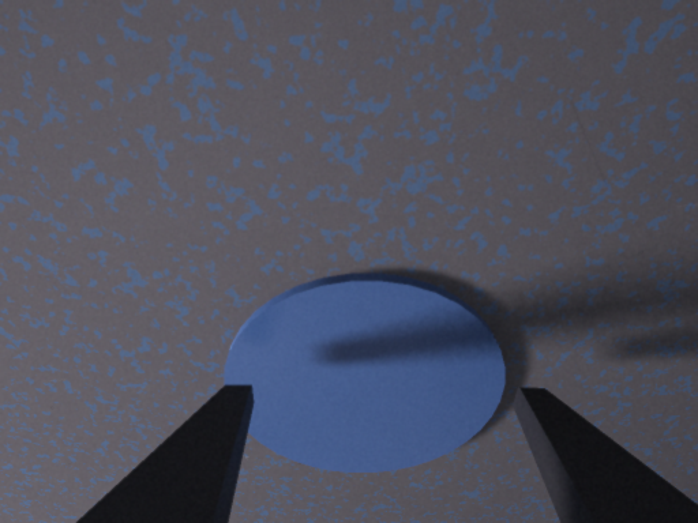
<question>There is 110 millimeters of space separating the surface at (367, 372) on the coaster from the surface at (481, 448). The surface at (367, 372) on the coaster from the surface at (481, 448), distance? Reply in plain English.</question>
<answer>The Euclidean distance from the surface at (367, 372) on the coaster to the surface at (481, 448) measures 110 millimeters.</answer>
